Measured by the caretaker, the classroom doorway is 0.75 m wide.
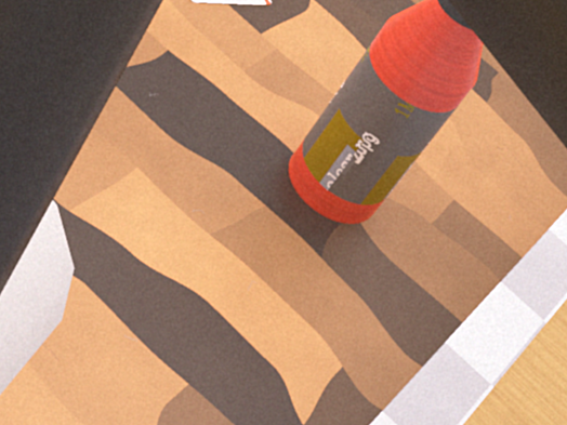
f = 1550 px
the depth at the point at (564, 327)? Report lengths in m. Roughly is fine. about 2.11 m
